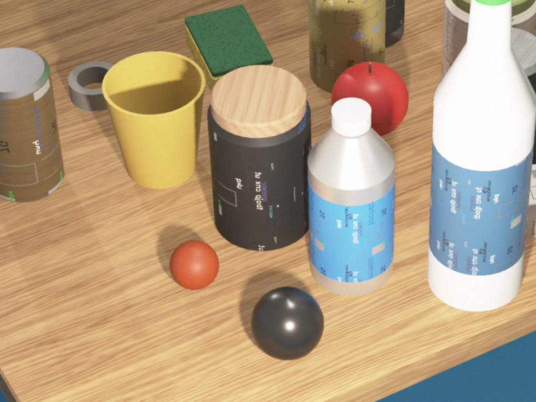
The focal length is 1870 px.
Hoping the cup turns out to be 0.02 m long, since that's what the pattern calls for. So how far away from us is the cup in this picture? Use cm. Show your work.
True size ≈ 11.4 cm
Edges: (142, 185), (157, 52)
Size in pixels = √((157 - 142)² + (185 - 52)²) = 134 px
Distance from the camera = focal length · true size / size in pixels = 1870 · 11.4 / 134 = 159.1 cm
